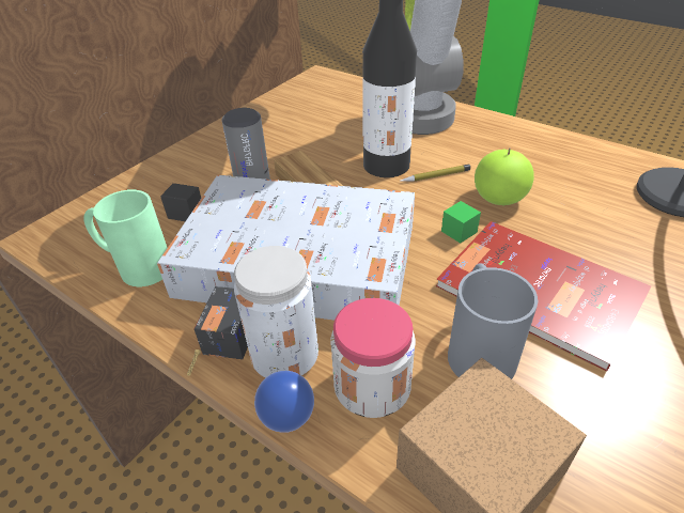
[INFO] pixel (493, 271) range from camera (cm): 52
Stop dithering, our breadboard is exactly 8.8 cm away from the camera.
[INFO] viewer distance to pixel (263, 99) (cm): 104.8
